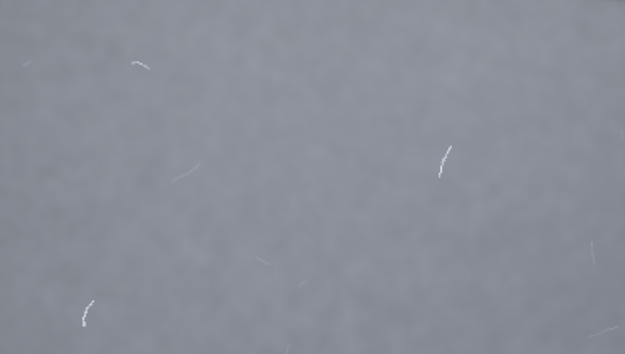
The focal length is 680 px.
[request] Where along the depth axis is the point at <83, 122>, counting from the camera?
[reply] 0.139 m
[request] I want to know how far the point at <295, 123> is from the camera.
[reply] 0.142 m
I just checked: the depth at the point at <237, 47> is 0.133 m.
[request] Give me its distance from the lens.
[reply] 0.133 m
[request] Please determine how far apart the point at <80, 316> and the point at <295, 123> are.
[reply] 0.058 m
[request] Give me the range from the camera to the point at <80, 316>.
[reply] 0.133 m
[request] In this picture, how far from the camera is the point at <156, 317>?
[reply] 0.134 m
